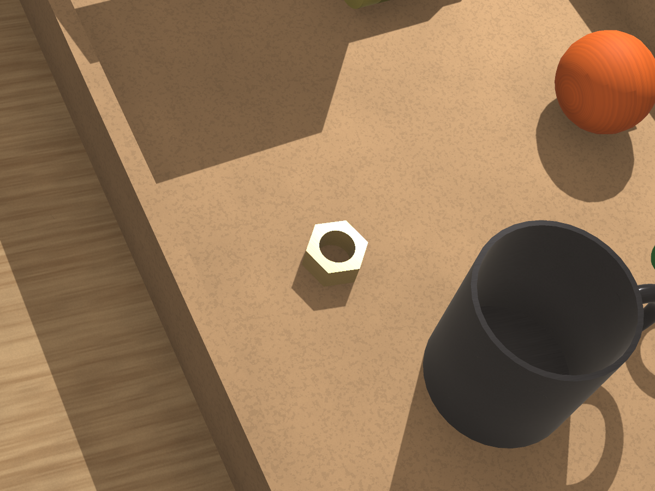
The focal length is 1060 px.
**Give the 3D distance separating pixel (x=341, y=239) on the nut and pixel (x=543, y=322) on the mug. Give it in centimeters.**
About 12.6 centimeters

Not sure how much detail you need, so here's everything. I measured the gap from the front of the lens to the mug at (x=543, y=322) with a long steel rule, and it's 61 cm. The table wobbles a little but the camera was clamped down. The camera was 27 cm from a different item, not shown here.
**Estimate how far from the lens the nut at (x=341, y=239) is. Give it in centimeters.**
About 61.5 centimeters

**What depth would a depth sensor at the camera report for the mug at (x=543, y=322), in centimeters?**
61 centimeters

